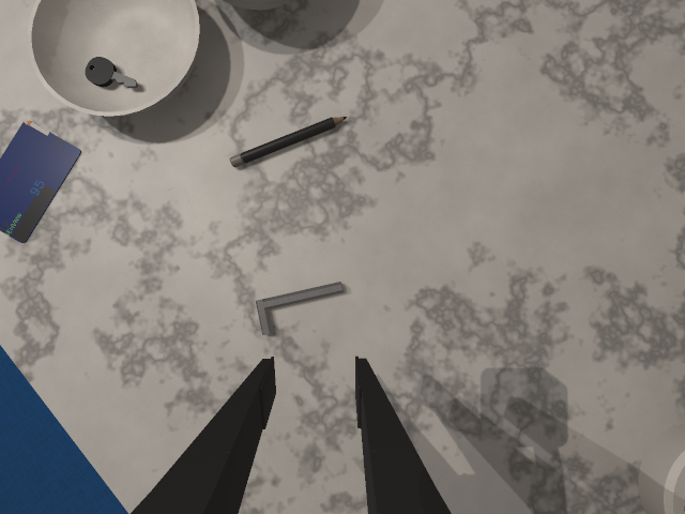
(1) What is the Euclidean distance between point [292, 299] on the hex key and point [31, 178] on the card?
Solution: 229 mm
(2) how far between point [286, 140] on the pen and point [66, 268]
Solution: 197 mm
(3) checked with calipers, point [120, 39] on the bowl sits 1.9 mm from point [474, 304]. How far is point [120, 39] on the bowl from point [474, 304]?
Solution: I think there's been a mix-up: it looks like 348 mm, not 1.9 mm.
